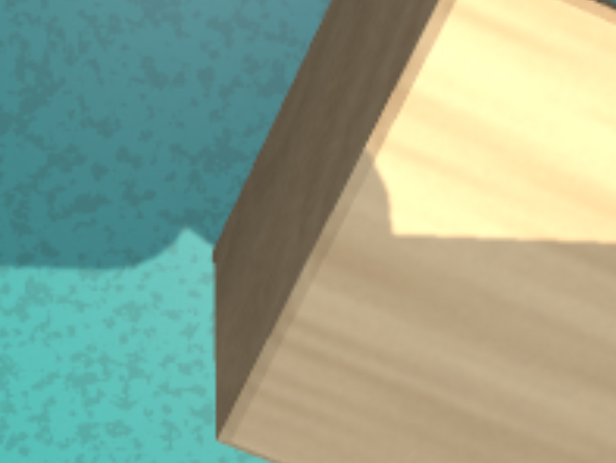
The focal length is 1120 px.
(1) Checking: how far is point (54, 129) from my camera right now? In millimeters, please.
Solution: 129
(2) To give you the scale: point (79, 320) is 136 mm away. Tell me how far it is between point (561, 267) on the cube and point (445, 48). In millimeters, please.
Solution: 20
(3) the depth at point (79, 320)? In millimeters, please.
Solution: 136
